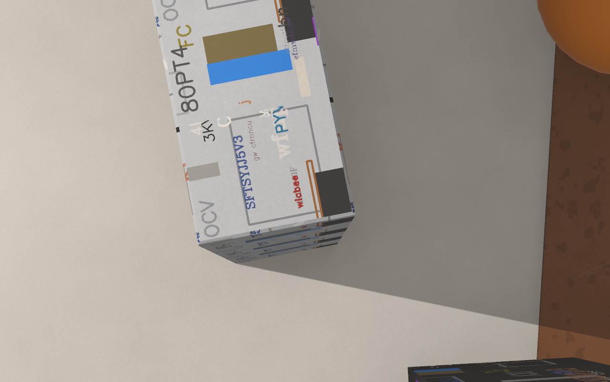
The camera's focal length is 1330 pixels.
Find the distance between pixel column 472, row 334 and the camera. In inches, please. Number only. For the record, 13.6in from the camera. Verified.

13.6

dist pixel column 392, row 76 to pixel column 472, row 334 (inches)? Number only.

2.8

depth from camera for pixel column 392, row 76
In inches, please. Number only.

13.8

